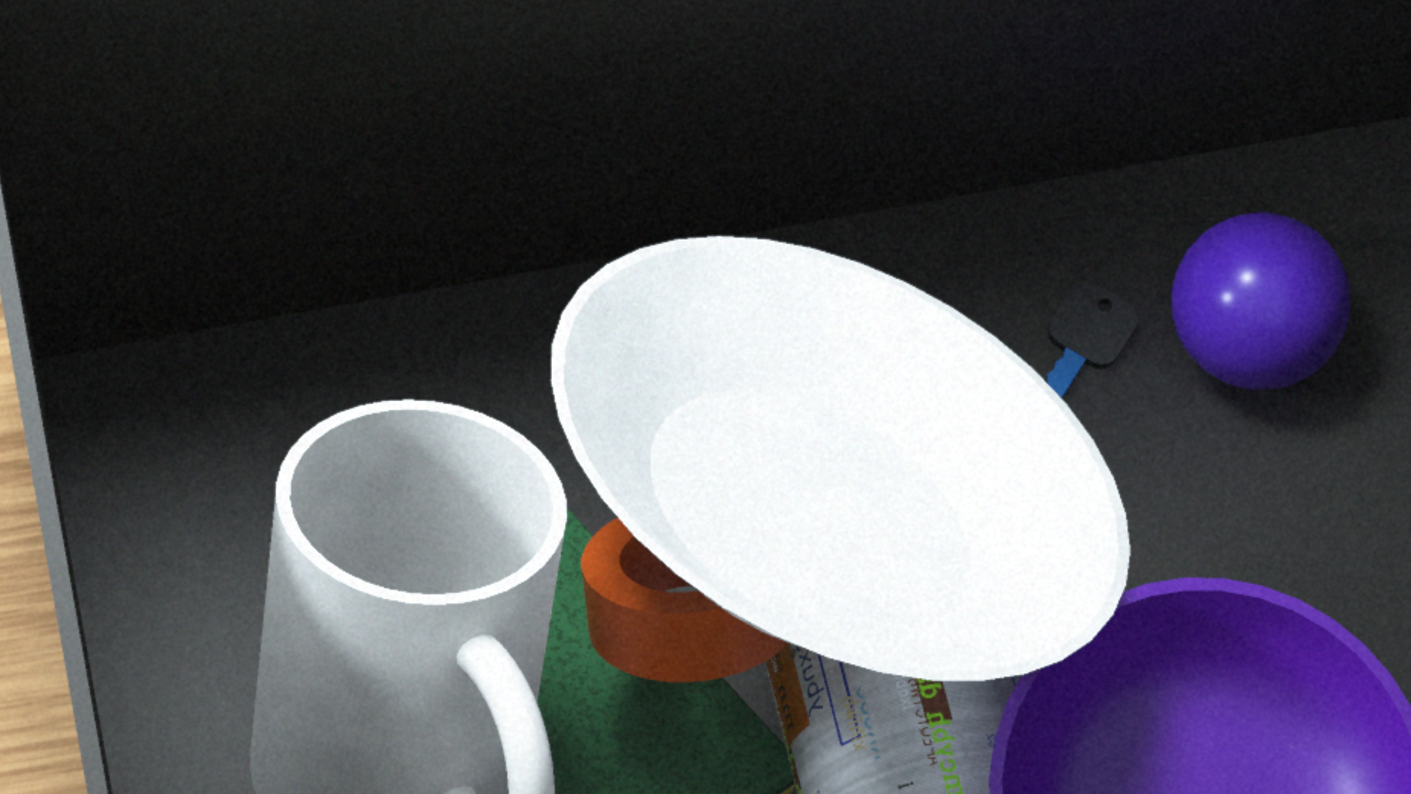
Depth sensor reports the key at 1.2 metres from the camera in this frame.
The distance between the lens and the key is 1.2 metres.
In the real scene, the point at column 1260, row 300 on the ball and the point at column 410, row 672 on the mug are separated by 0.3 metres, point to point.
